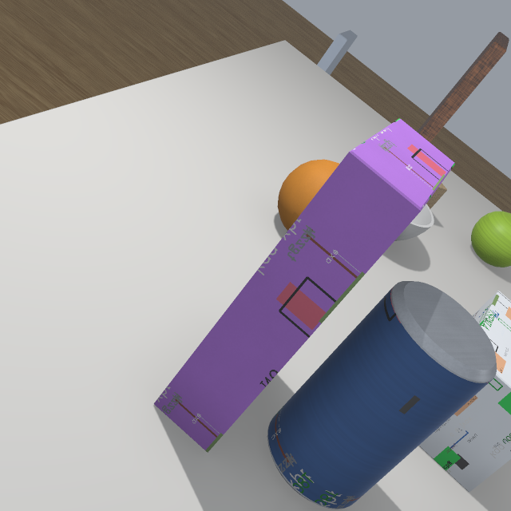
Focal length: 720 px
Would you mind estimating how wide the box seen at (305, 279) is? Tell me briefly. In reality, the box seen at (305, 279) is 1.5 inches wide.
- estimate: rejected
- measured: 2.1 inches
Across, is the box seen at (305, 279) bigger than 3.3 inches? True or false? False
